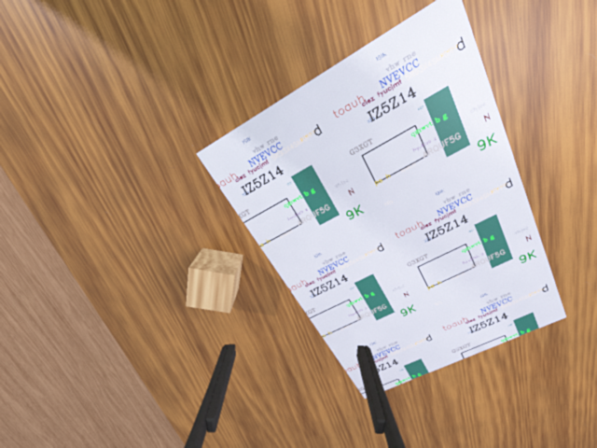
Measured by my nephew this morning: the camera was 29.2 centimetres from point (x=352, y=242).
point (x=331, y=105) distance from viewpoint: 24.9 centimetres
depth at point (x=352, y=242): 29.2 centimetres
